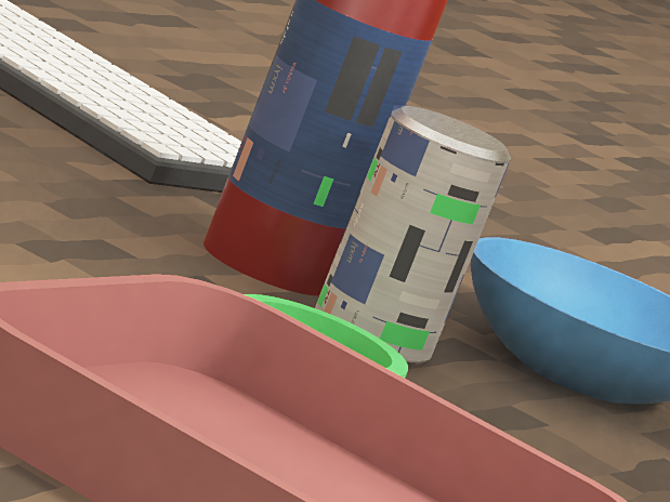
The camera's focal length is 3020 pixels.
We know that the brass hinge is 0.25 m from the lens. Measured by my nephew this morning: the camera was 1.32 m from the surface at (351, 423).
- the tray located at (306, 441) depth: 1.31 m
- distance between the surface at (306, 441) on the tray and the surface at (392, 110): 0.29 m
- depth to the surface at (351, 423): 1.32 m
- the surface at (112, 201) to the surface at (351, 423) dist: 0.32 m
